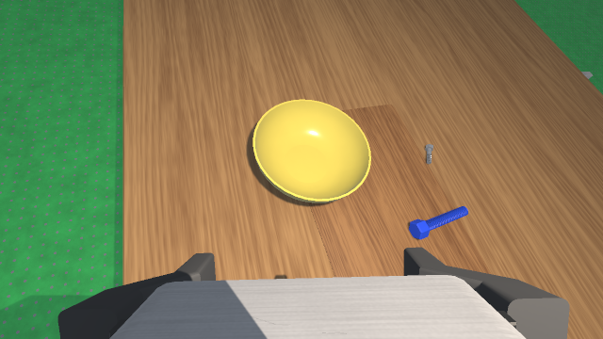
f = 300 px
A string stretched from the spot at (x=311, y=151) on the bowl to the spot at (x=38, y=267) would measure 112.9 centimetres.
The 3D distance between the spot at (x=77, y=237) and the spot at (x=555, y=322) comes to 136.5 centimetres.
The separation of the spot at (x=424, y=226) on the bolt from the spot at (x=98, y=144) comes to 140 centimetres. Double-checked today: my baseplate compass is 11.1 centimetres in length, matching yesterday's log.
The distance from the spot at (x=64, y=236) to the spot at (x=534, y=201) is 143.8 centimetres.
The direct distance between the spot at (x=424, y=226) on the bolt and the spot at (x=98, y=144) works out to 140 centimetres.
